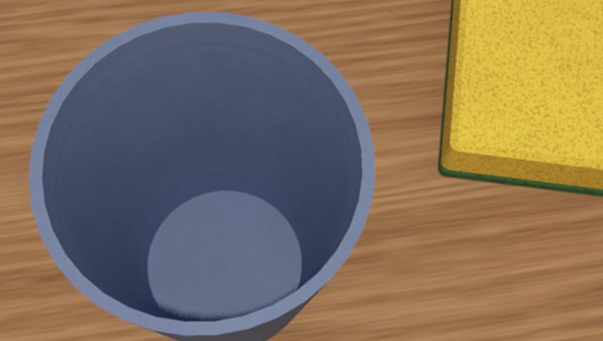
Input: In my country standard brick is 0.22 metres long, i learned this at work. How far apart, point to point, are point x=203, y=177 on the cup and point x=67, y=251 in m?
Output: Approximately 0.094 metres.
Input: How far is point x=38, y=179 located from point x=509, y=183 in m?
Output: They're about 0.167 metres apart.
